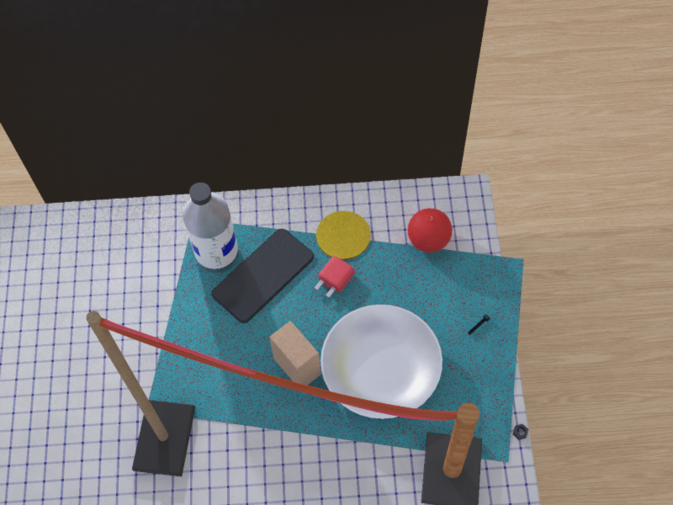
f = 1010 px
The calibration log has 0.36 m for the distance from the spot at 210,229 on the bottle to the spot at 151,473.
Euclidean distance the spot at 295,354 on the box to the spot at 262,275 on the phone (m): 0.19
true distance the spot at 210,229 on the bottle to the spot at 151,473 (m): 0.36
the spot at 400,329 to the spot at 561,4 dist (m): 1.48
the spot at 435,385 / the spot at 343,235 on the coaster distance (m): 0.3
